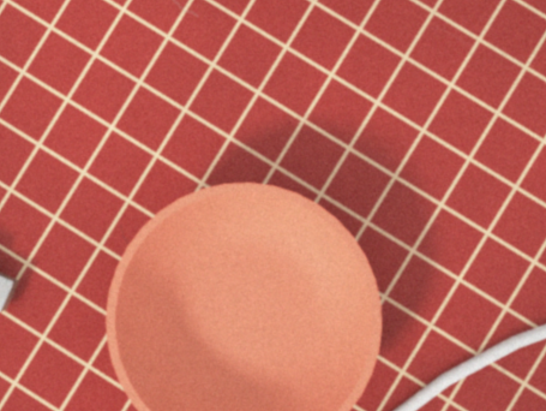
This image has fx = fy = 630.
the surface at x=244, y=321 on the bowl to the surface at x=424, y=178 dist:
0.08 m
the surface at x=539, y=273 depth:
0.23 m
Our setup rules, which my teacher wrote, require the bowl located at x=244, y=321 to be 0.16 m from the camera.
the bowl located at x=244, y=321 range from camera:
0.23 m
